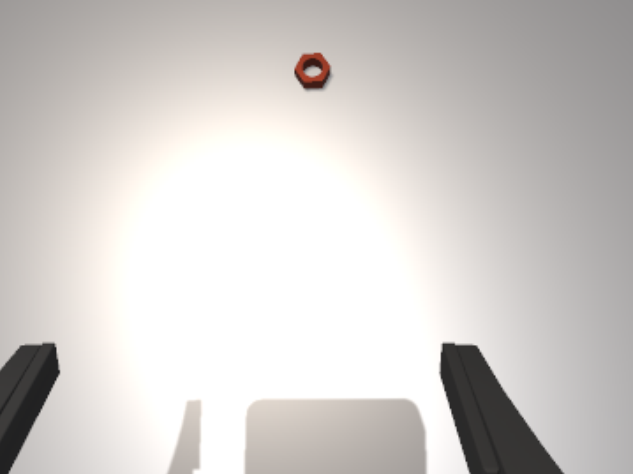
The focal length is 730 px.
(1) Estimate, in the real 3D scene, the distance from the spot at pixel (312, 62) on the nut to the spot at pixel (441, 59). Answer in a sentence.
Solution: It comes to 67 millimetres.
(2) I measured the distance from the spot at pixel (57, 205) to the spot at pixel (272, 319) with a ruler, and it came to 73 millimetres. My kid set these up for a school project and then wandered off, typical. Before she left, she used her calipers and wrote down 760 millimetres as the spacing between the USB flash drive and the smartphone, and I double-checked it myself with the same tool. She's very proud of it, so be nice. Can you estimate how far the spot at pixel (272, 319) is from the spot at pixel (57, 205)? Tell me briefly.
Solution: Straight line: 73 millimetres.
